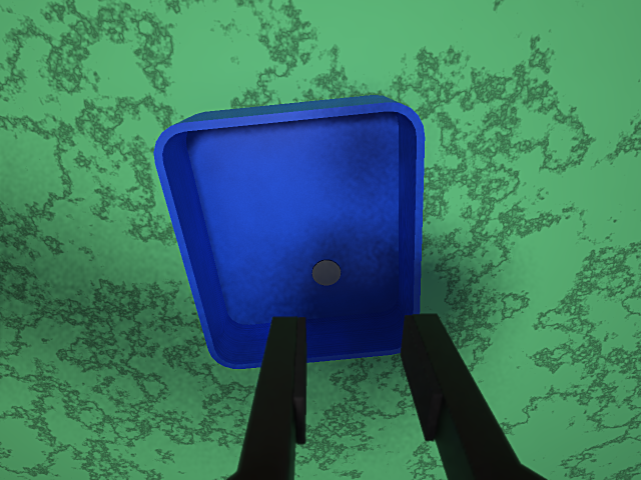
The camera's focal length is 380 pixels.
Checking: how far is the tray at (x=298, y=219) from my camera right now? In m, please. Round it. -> ~0.27 metres.
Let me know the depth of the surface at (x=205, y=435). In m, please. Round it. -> ~0.37 metres.
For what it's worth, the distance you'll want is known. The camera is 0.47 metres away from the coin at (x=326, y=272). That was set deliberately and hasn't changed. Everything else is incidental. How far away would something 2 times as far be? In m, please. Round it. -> 0.94 metres.
